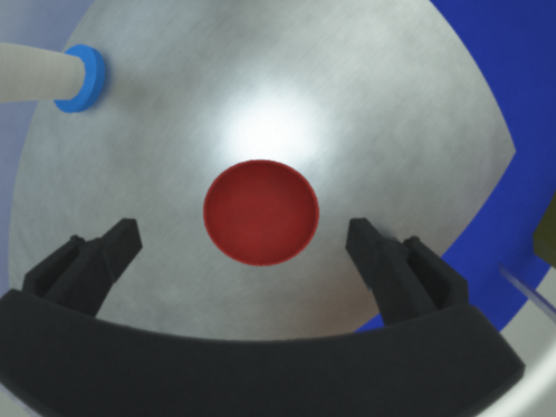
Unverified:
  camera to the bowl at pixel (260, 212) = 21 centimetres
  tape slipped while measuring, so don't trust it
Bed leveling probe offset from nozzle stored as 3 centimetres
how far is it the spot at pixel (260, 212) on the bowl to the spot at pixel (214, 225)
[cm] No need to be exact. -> That's roughly 5 centimetres.
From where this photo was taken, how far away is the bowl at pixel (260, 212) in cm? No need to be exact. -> About 26 centimetres.
